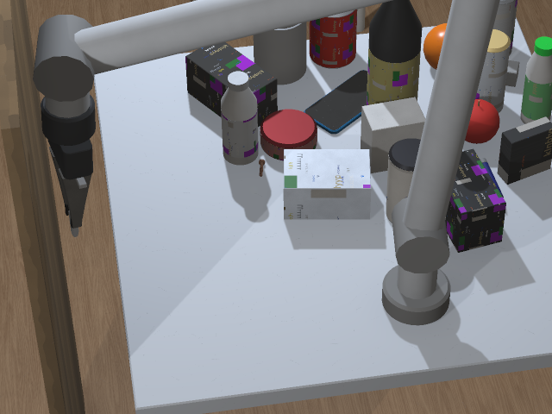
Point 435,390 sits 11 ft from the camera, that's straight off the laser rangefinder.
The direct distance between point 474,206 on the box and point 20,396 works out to 4.3 ft.
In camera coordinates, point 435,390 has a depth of 11 ft.
